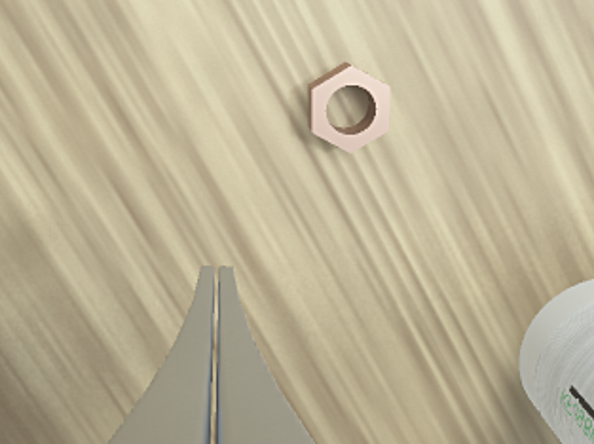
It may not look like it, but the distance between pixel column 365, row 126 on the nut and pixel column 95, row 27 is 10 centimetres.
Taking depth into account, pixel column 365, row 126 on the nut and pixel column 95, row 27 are 10 centimetres apart.
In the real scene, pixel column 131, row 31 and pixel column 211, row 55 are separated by 3 centimetres, point to point.
